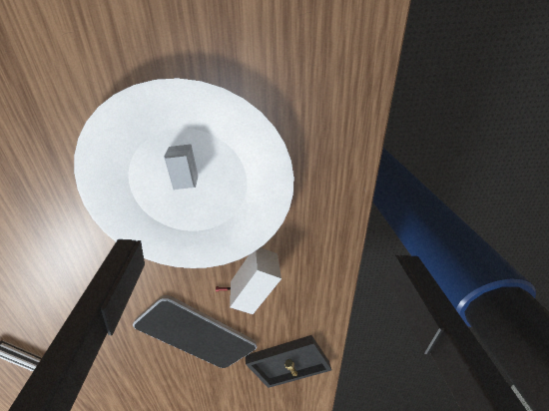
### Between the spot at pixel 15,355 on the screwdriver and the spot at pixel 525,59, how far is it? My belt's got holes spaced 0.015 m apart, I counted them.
about 1.358 m

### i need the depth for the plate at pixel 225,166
about 0.261 m

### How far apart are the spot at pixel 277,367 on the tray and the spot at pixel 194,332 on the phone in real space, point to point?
about 0.155 m

